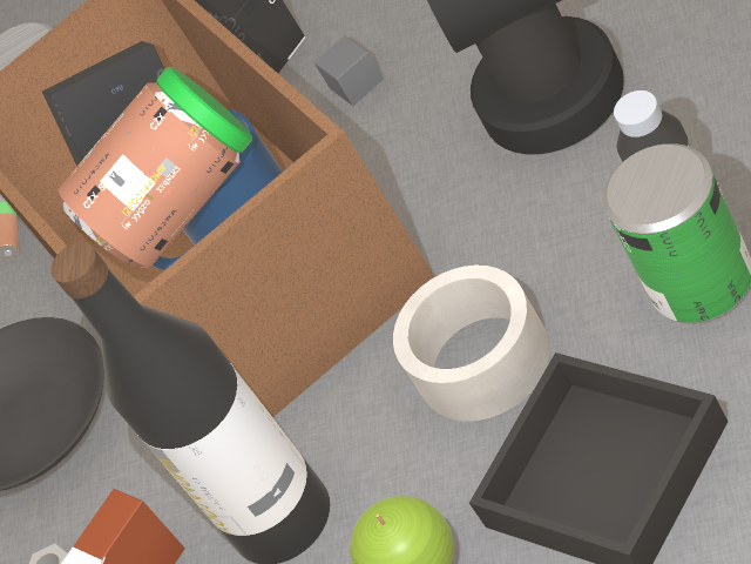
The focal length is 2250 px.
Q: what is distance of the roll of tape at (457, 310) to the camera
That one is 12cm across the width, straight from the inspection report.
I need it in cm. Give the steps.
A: Actual span = 12.0 cm (from the question)
Edge pixels: (411, 379), (532, 307)
Span in pixels = sqrt((532 - 411)^2 + (379 - 307)^2) = 141 px
Depth = focal length * actual span / span in pixels = 2250 * 12.0 / 141 = 191.5 cm
